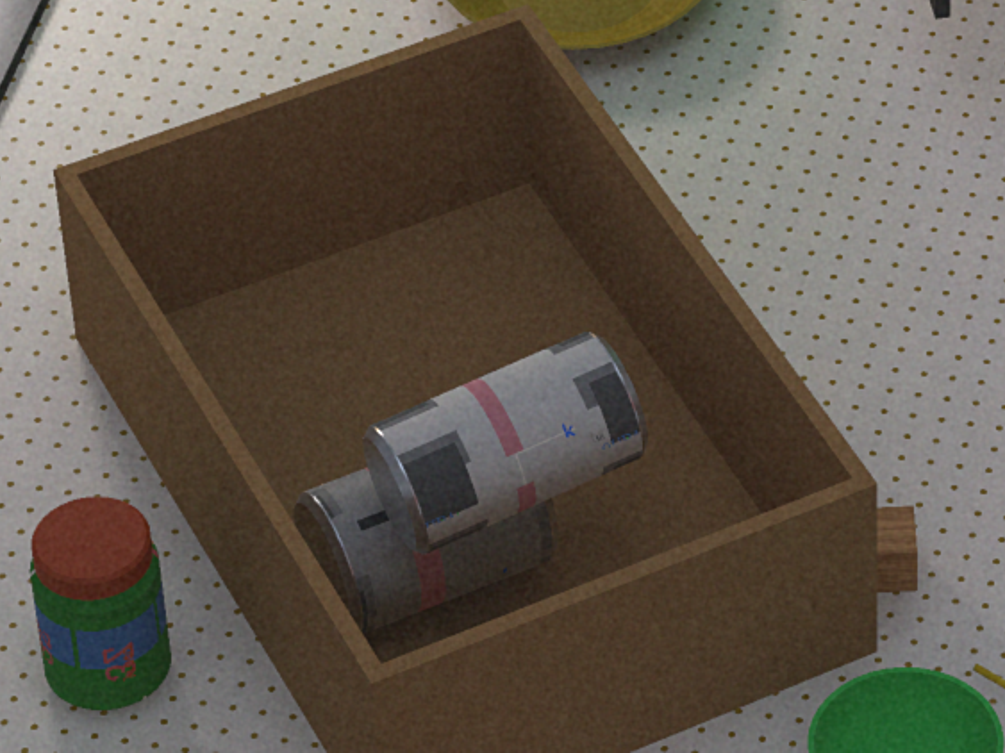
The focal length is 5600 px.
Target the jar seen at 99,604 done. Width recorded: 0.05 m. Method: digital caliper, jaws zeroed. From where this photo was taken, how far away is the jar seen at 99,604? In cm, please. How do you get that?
True size ≈ 5.0 cm (given)
Edges: (37, 612), (162, 594)
Size in pixels = √((162 - 37)² + (612 - 594)²) = 126 px
Depth = focal length · true size / size in pixels = 5600 · 5.0 / 126 = 222.2 cm
